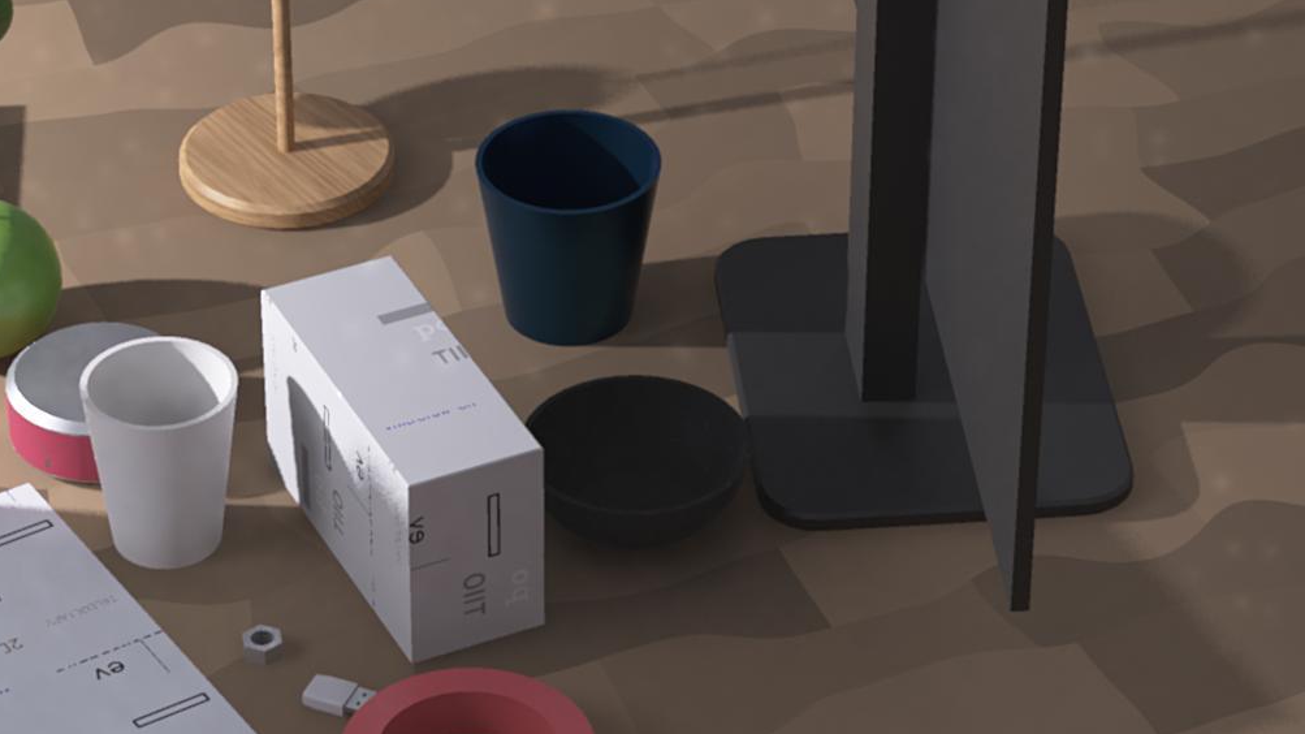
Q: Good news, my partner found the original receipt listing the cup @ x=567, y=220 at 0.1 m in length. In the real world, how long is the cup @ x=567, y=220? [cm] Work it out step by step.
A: True size = 10.0 cm (as stated)
Answer: 10.0 cm
